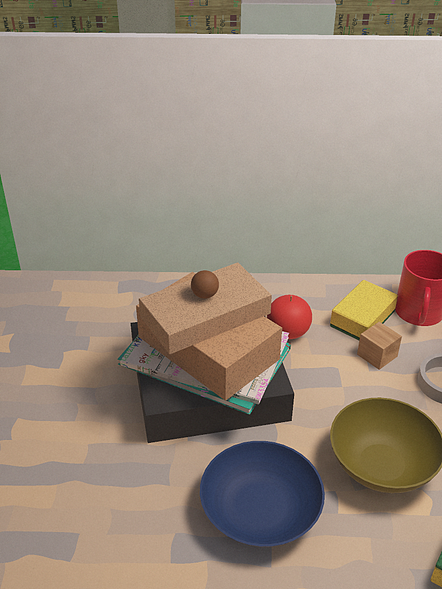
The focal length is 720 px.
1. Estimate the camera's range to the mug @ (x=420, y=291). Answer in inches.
47.9
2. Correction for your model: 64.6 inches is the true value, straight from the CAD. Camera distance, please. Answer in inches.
64.6
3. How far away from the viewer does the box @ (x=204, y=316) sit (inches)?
52.9
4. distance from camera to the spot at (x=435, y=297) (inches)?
64.8
